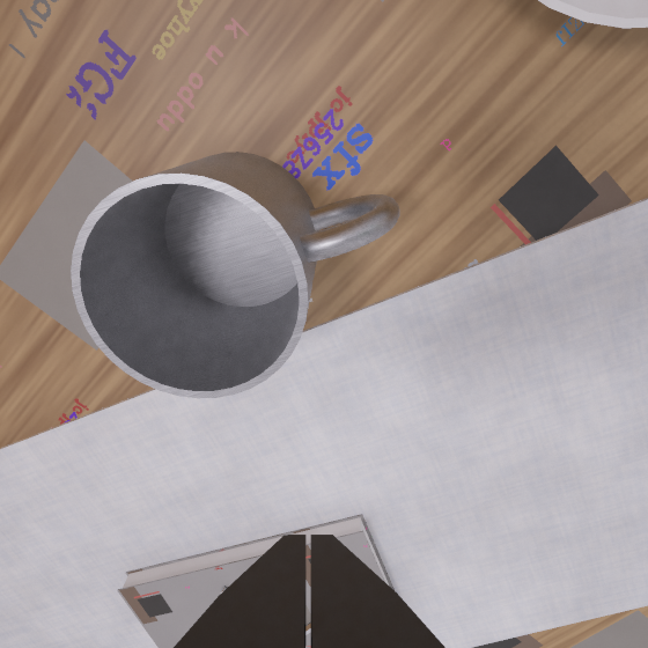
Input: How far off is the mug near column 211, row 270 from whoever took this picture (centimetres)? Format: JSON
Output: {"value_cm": 25.3}
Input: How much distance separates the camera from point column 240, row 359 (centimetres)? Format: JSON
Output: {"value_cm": 20.2}
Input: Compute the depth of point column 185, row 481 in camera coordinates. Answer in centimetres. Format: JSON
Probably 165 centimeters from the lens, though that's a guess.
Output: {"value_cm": 31}
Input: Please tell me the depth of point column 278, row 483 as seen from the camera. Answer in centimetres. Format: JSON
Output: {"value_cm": 30.7}
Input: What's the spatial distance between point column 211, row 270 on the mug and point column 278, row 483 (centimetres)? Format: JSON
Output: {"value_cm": 14.1}
